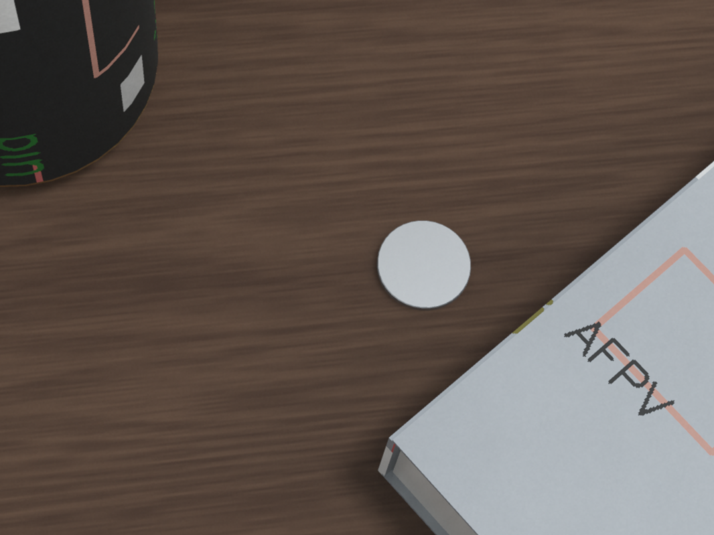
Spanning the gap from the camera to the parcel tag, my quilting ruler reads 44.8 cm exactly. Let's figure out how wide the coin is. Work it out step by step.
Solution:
Distance ~ 39.2 cm
Edge pixels: (377, 265), (470, 265)
Apparent span = 470 - 377 = 93 px
Focal length ~ 1720 px
Actual span = distance * apparent span / focal length = 39.2 * 93 / 1720 = 2.1 cm
